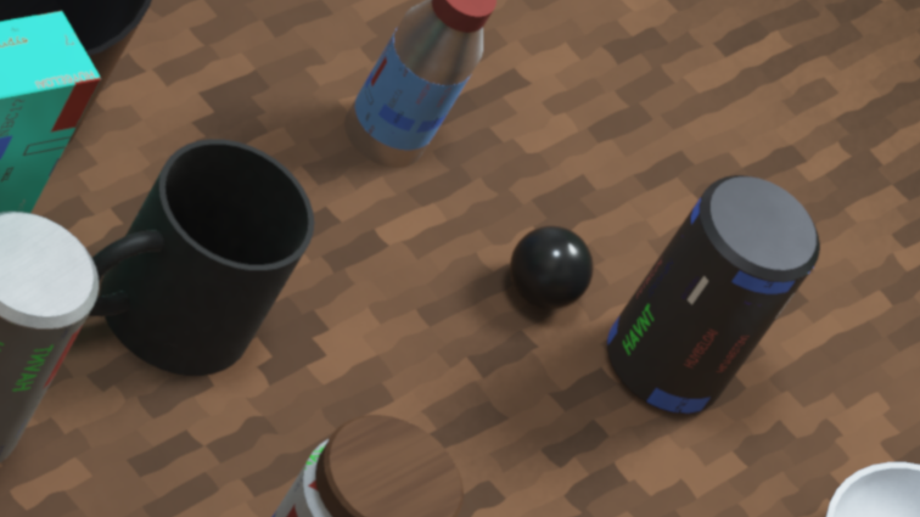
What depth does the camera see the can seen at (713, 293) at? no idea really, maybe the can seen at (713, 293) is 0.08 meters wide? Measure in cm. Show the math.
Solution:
Physical span ≈ 6.4 cm
Opposite edges: (659, 258), (765, 331)
Apparent span = √((765 - 659)² + (331 - 258)²) = 129 px
Focal length ≈ 4700 px
Depth = focal length · physical span / apparent span = 4700 · 6.4 / 129 = 233.2 cm
